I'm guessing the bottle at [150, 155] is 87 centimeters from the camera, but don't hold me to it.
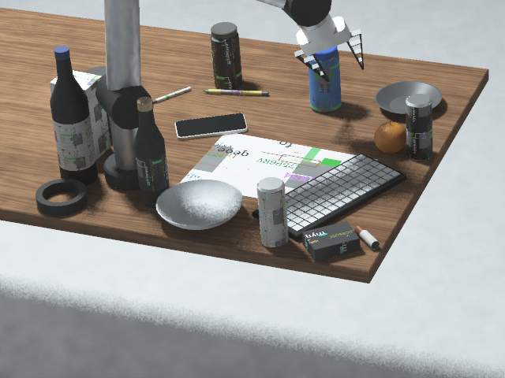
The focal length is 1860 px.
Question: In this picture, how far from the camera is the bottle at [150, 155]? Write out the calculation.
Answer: Physical size ≈ 5.9 cm
Opposite edges: (135, 154), (165, 150)
Size in pixels = √((165 - 135)² + (154 - 150)²) = 30 px
Depth = focal length · physical size / size in pixels = 1860 · 5.9 / 30 = 365.8 cm
